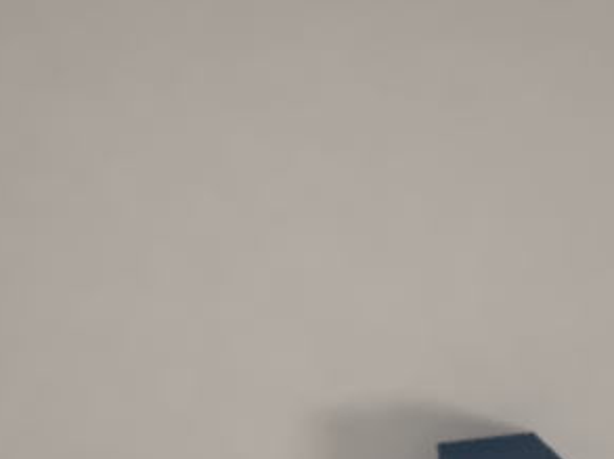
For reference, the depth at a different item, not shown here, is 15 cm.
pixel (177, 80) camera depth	28 cm.
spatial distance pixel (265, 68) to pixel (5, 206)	14 cm.
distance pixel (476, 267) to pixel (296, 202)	9 cm.
